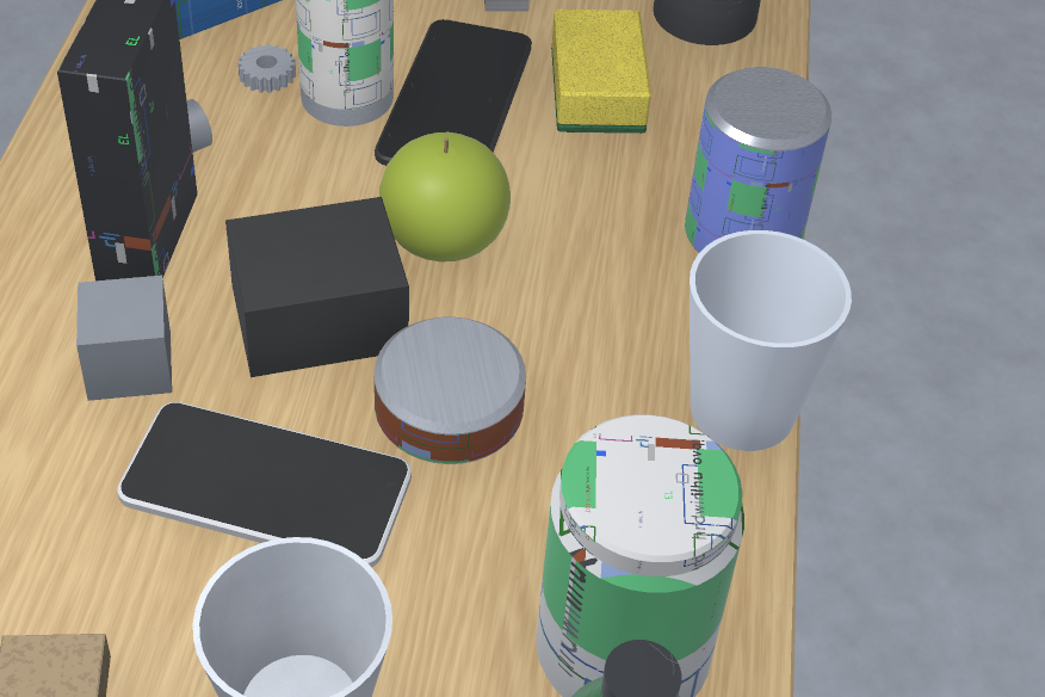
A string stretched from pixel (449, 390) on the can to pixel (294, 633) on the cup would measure 163 mm.
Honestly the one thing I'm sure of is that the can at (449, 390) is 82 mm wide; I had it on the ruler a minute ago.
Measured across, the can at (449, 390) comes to 82 mm.
